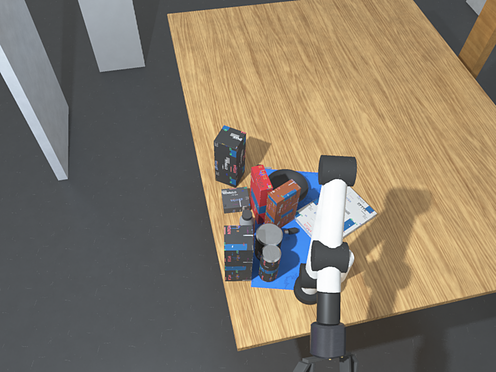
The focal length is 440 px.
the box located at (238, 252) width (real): 72 mm
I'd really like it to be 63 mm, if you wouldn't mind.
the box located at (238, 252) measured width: 72 mm
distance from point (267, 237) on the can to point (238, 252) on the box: 130 mm
